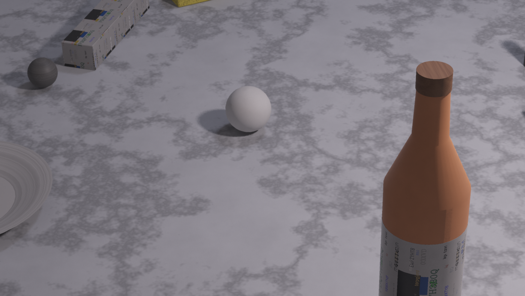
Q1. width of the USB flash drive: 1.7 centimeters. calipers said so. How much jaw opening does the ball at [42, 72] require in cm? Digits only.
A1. 3.9

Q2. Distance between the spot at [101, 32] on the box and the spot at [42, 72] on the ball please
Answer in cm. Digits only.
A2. 11.5

